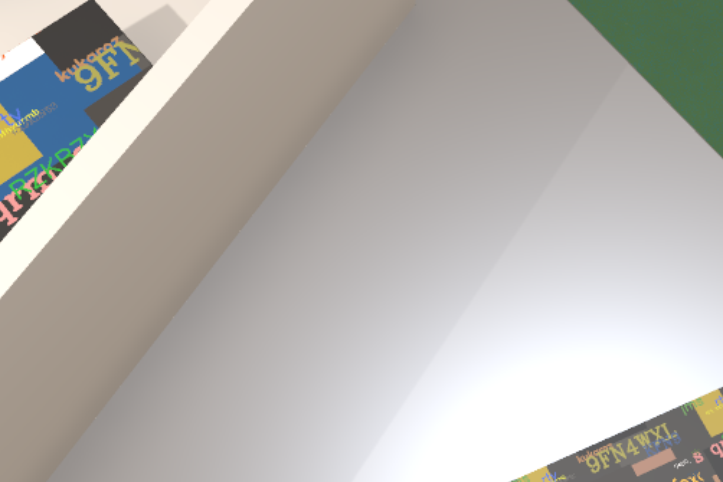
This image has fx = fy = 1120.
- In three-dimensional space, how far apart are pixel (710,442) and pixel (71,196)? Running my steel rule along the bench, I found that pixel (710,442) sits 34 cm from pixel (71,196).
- 34 cm
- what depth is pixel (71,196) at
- 42 cm
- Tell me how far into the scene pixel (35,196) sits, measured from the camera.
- 57 cm
